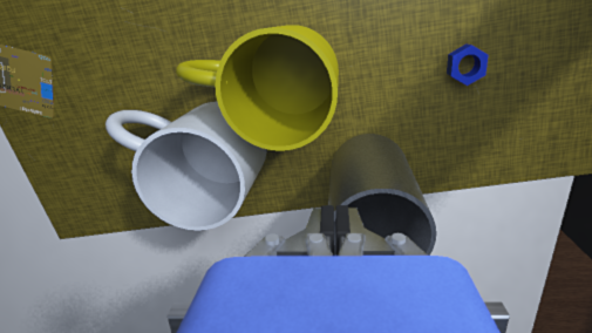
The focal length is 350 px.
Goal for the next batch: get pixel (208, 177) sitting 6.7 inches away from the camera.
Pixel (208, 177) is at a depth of 12.8 inches.
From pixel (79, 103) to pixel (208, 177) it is 4.9 inches.
